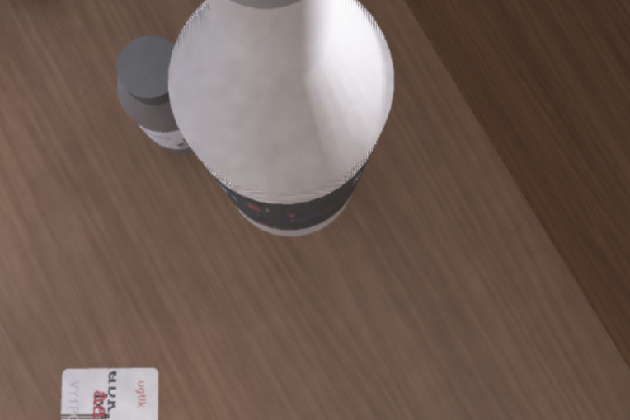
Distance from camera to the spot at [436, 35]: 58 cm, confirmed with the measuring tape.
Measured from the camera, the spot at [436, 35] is 58 cm away.
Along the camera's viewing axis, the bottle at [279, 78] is 19 cm out.
